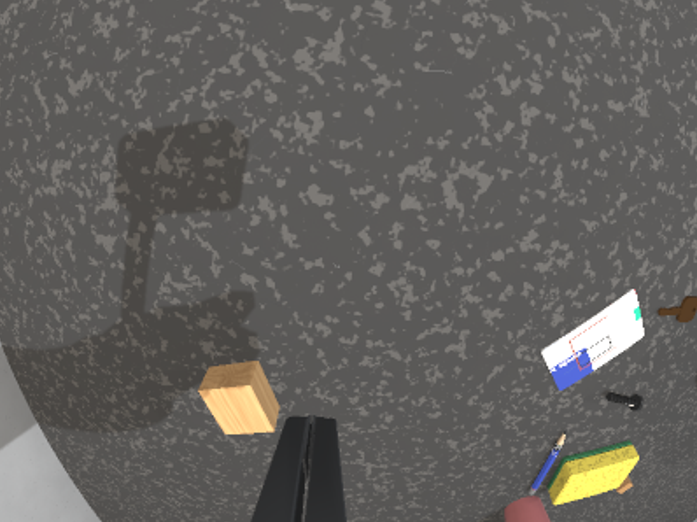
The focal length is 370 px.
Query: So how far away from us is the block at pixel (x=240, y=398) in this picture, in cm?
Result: 22.1cm
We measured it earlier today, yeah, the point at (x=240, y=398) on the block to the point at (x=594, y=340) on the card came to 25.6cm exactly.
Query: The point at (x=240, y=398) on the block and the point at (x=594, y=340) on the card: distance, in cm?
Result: 25.6cm
